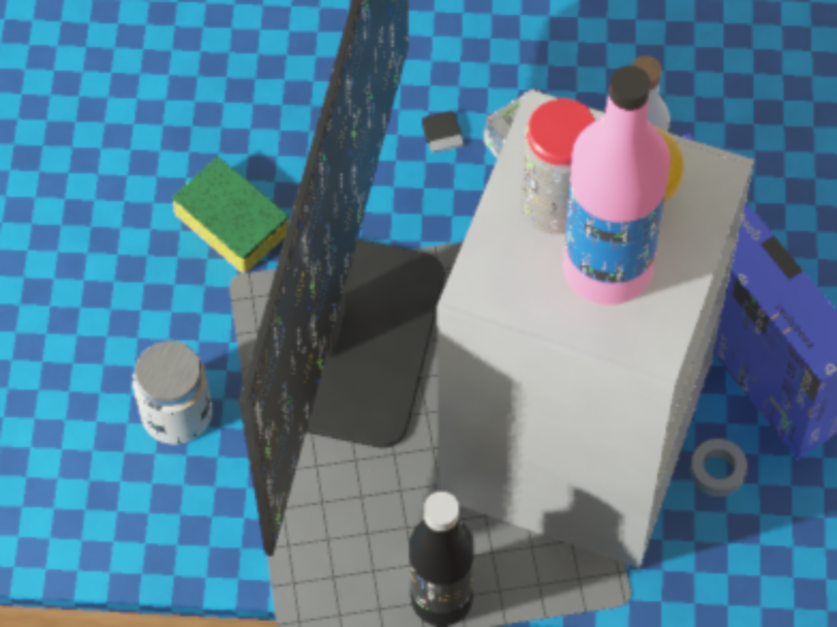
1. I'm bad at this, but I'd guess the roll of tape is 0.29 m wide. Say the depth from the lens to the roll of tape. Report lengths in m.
2.53
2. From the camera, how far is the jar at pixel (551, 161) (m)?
2.09
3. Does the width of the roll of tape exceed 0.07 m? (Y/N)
N
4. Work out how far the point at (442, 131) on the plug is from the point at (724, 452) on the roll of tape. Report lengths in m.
0.46
